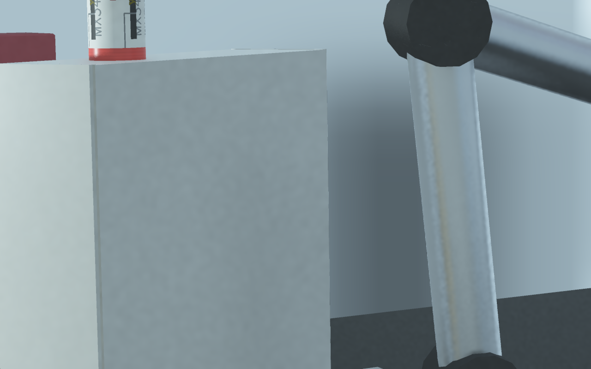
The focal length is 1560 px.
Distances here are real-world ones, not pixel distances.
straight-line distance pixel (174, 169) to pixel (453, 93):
0.36 meters.
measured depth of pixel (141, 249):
1.84 meters.
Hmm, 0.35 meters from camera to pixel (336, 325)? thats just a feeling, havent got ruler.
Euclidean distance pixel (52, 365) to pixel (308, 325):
0.46 meters.
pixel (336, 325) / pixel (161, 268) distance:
5.31 meters.
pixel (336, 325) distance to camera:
7.15 meters.
